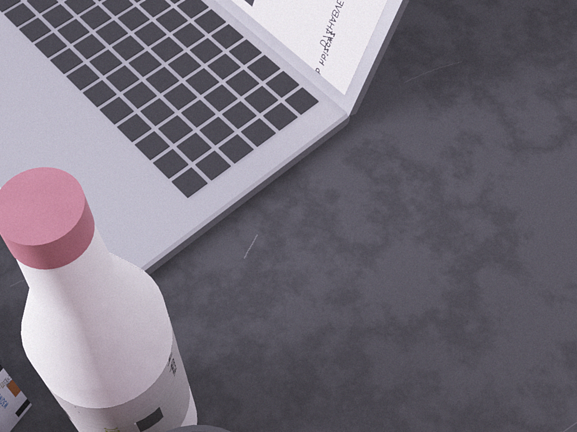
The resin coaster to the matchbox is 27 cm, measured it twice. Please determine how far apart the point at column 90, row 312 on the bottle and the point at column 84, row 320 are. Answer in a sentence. A string stretched from the point at column 90, row 312 on the bottle to the point at column 84, row 320 would measure 0.4 cm.
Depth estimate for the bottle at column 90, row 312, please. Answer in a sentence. The z-distance from the camera to the bottle at column 90, row 312 is 33 cm.
